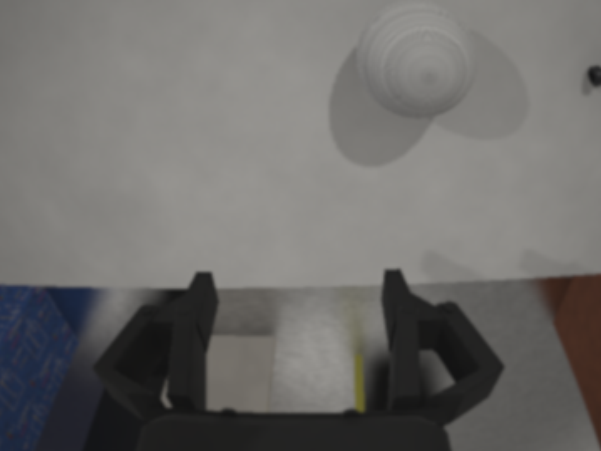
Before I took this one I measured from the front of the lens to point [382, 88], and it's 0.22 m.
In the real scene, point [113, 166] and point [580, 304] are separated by 2.167 m, point to point.
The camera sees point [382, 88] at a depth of 0.22 m.
